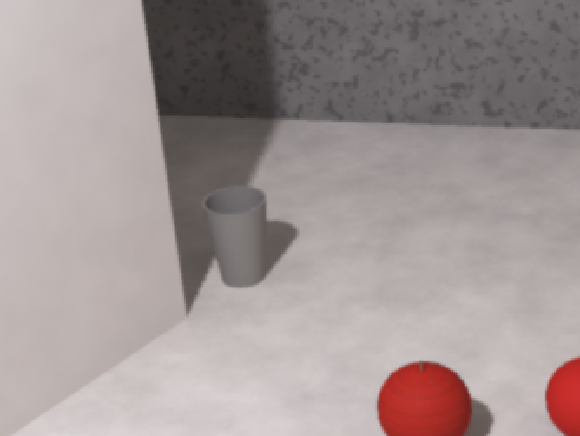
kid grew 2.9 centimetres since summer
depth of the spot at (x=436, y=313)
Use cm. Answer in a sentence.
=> The spot at (x=436, y=313) sits about 175 centimetres away.
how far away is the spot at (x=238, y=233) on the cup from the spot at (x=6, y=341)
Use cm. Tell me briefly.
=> roughly 31 centimetres
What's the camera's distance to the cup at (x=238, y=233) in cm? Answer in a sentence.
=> The cup at (x=238, y=233) sits about 180 centimetres away.
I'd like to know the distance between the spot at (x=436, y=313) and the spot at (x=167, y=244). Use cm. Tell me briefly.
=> Around 28 centimetres.
